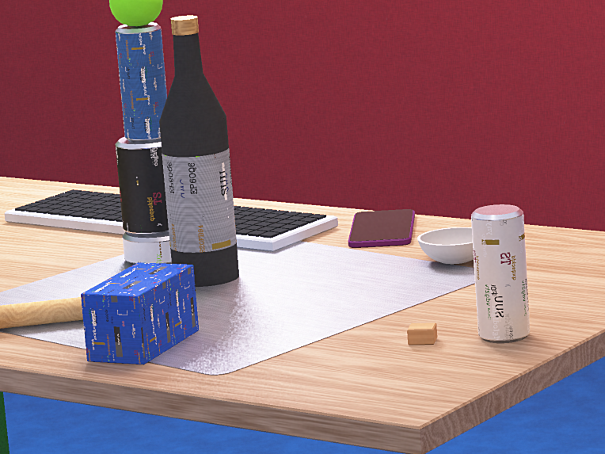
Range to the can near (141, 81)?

3.05 m.

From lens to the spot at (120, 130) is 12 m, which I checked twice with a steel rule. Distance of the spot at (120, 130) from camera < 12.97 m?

Yep.

